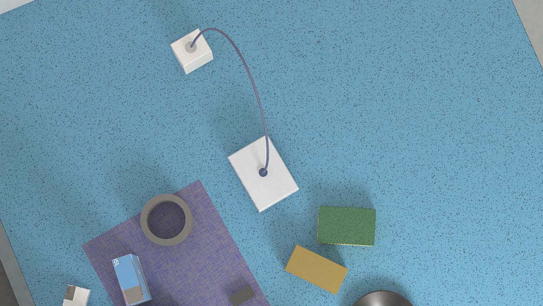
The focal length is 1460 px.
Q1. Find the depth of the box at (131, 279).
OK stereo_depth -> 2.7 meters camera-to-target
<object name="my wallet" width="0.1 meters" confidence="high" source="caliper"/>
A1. That's 2.7 meters.

